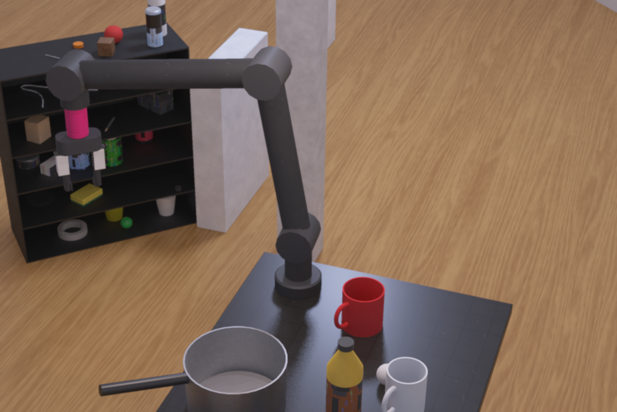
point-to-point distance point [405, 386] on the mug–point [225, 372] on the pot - 0.39m
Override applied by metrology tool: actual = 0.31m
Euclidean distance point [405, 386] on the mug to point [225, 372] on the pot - 0.31m
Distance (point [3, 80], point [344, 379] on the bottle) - 1.62m
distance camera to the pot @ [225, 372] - 1.83m
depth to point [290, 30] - 2.85m
